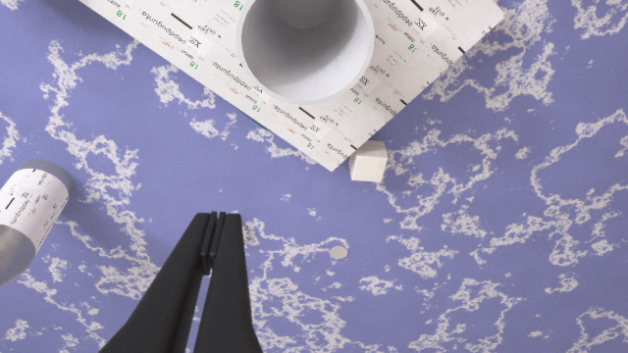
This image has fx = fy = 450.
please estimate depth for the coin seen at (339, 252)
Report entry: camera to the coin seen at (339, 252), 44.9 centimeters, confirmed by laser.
44.9 centimeters
